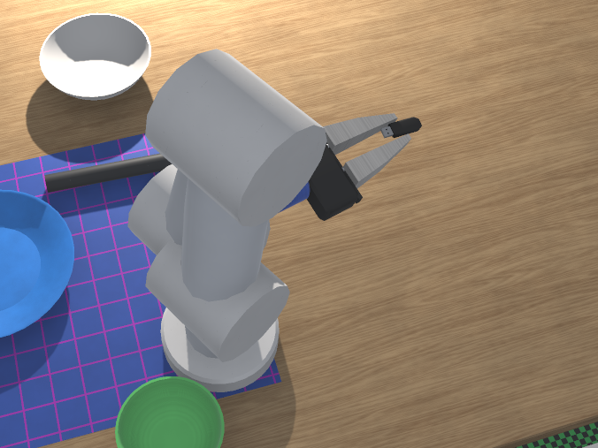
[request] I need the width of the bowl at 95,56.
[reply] The physical width of the bowl at 95,56 comes out to 16 cm.
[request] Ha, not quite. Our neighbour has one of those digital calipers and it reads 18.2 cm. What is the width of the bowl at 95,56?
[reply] For the bowl at 95,56, the width is 18.2 cm.
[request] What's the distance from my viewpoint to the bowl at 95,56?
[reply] Seen from the camera, the bowl at 95,56 lies at a depth of 153 cm.
